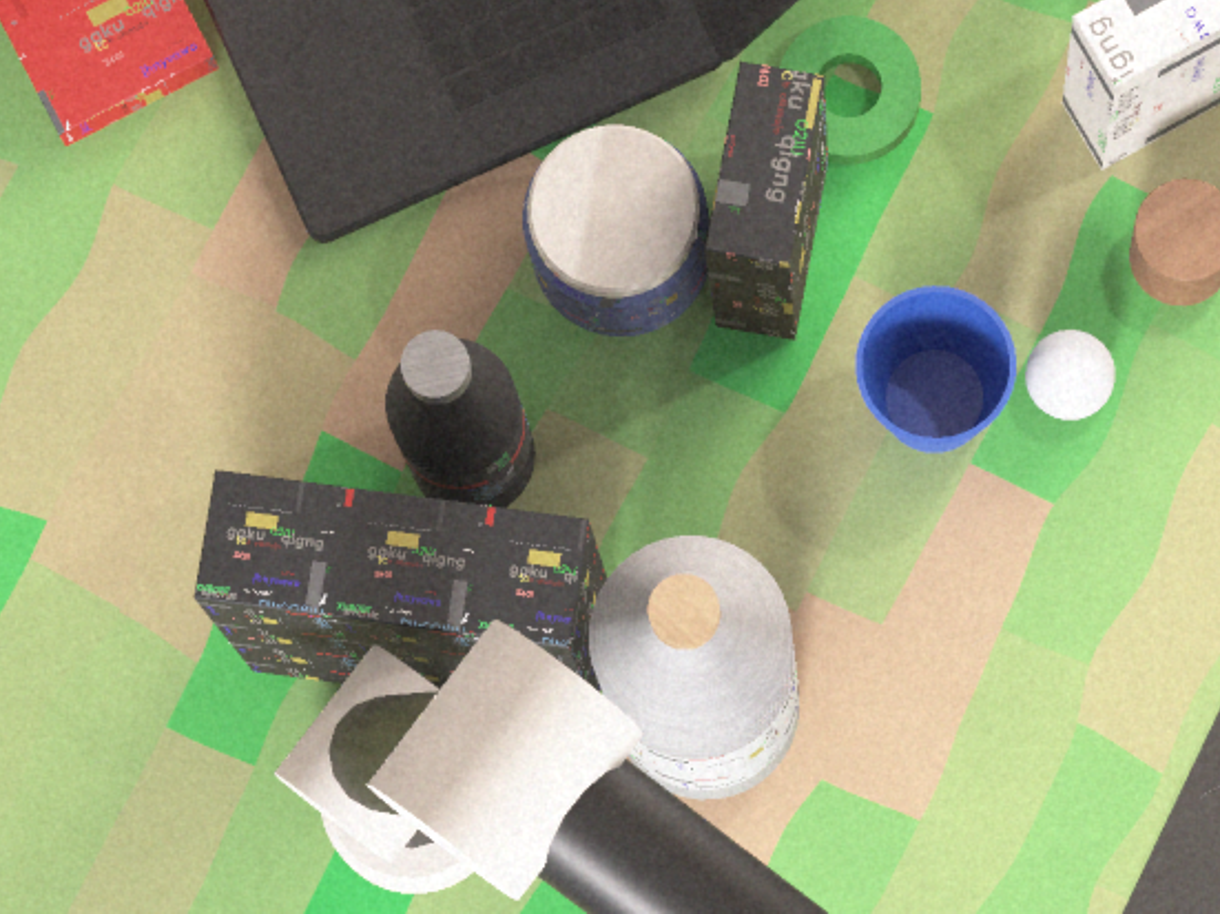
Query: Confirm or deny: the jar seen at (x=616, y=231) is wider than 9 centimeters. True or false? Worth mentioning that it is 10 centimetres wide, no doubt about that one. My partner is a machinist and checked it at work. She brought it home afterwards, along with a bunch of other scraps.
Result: True
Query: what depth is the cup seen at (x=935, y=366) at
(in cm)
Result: 312 centimeters
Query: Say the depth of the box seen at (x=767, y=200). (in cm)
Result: 294 centimeters
